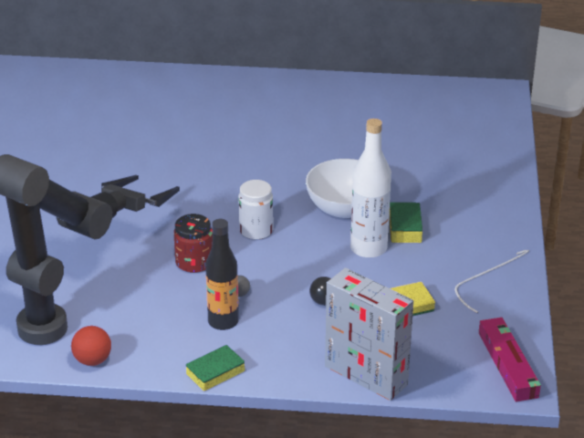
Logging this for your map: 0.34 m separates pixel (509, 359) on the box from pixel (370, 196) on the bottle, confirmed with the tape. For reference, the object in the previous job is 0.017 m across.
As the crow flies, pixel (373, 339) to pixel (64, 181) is 0.72 m.
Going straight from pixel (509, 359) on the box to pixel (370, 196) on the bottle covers 0.34 m.
